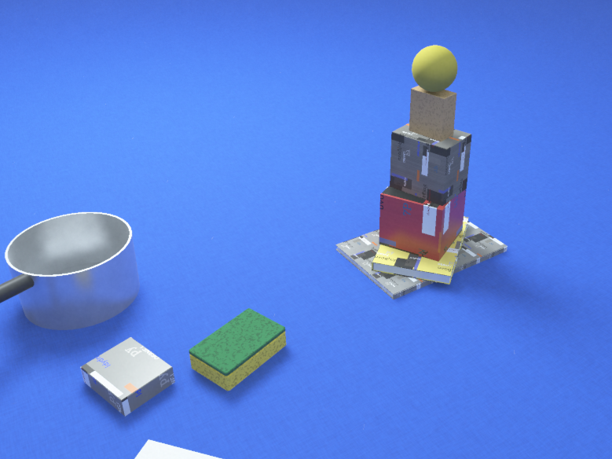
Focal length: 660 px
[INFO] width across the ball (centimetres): 7
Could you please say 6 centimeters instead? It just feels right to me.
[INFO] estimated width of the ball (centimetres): 7
